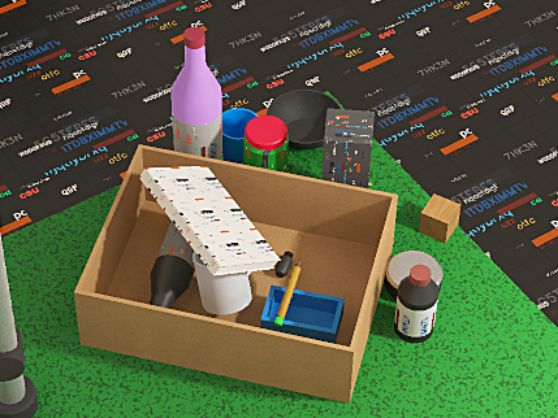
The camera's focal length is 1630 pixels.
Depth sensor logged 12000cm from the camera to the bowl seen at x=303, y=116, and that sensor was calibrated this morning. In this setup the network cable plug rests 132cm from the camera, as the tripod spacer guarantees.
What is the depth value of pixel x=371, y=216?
244cm

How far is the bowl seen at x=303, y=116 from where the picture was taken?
Roughly 267cm. The 12000cm figure must have the wrong number or unit.

